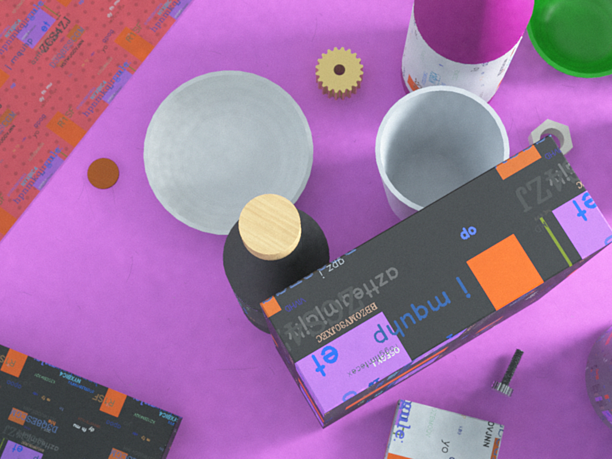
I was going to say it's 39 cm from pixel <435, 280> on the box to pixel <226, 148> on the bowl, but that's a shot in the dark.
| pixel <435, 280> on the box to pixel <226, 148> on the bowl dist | 28 cm |
